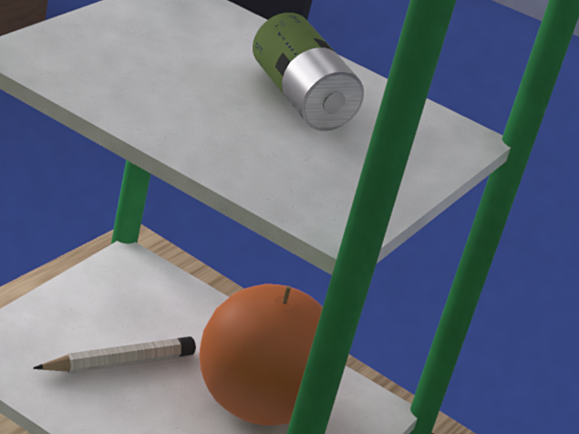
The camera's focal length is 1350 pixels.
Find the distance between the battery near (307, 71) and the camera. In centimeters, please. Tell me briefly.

The camera sees the battery near (307, 71) at a depth of 63.9 centimetres.

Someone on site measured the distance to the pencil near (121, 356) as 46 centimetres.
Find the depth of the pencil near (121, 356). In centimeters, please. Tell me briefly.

The pencil near (121, 356) sits 46 centimetres from the camera.

